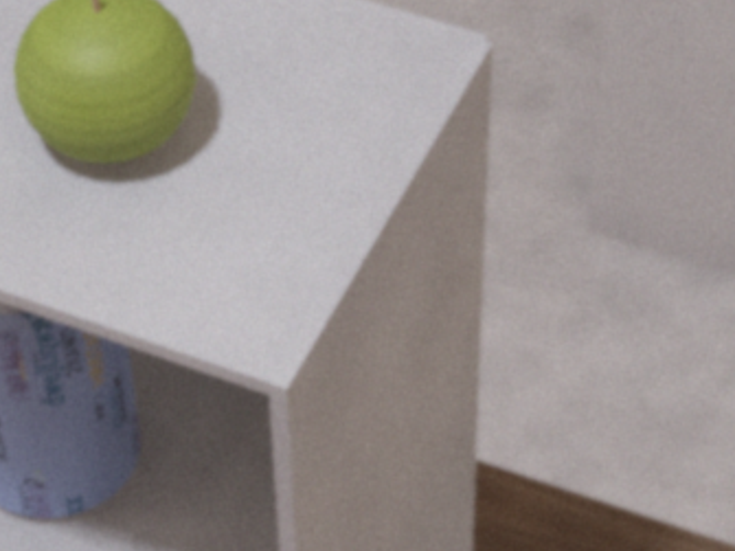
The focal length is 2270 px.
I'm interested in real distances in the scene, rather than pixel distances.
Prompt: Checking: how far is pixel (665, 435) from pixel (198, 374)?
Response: About 56.4 in.

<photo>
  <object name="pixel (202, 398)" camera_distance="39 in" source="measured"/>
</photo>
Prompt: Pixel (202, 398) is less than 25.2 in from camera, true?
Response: no

